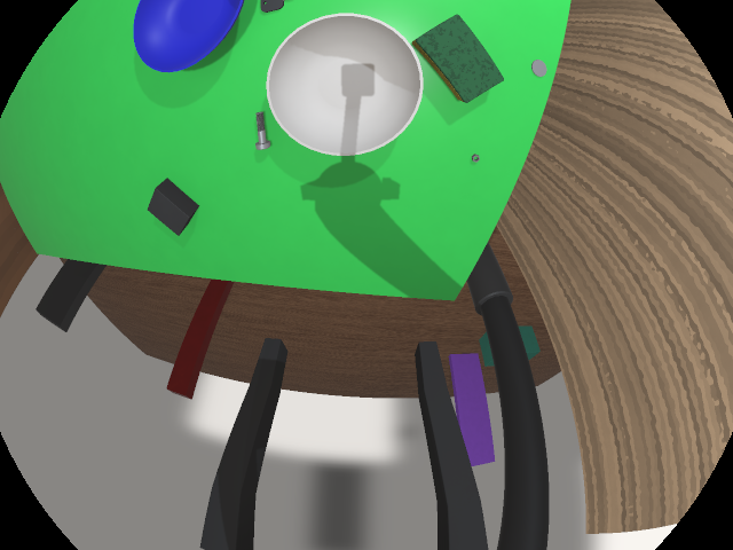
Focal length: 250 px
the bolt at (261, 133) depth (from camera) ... 0.25 m
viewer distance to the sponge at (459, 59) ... 0.17 m
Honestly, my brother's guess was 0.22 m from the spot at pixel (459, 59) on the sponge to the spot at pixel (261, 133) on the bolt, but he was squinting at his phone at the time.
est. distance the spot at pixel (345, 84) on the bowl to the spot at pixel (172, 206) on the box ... 0.31 m
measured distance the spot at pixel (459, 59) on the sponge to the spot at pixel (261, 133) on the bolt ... 0.24 m
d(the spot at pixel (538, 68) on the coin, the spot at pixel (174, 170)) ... 0.53 m
